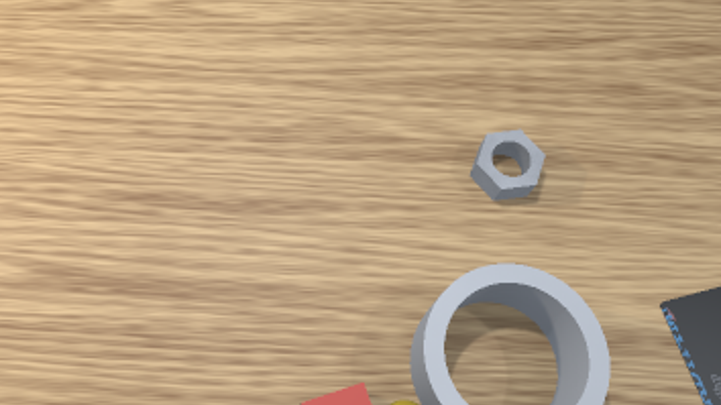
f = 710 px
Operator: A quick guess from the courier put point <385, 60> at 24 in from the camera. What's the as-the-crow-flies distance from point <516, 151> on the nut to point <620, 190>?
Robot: 2.8 in.
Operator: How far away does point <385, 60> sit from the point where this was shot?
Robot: 19.4 in.
